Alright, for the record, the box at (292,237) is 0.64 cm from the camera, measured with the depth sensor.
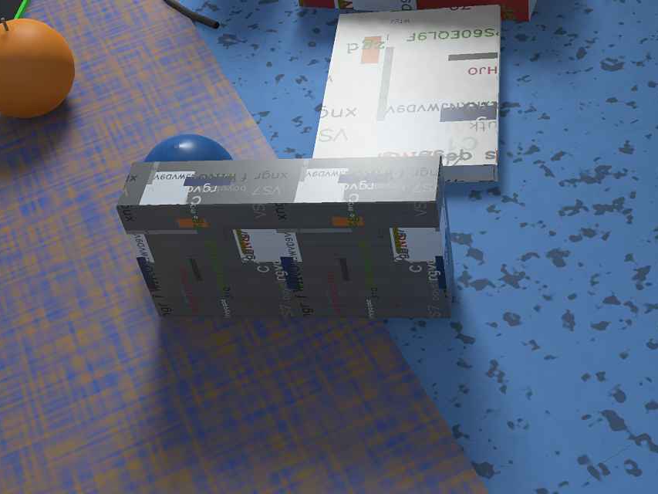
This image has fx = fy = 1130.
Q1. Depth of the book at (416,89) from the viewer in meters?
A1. 0.81 meters.

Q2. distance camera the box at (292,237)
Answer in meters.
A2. About 0.64 meters, going by the photo. Is 0.64 cm a typo?

